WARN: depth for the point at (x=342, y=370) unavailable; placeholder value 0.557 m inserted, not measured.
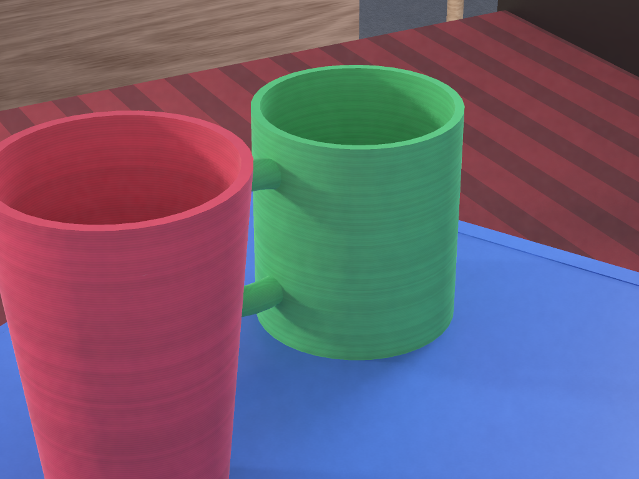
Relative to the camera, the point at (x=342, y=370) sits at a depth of 0.462 m.
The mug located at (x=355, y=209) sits 0.44 m from the camera.
